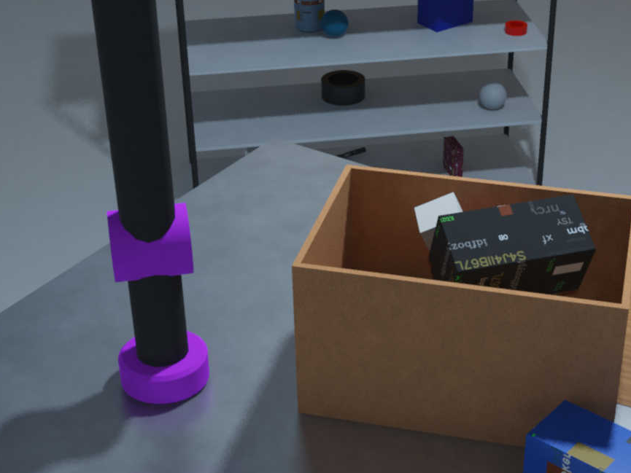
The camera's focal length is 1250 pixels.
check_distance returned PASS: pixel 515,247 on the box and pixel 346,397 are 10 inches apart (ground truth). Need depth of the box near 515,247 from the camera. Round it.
51 inches
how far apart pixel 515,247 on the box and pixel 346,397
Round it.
10 inches
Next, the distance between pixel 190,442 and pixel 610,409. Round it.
18 inches
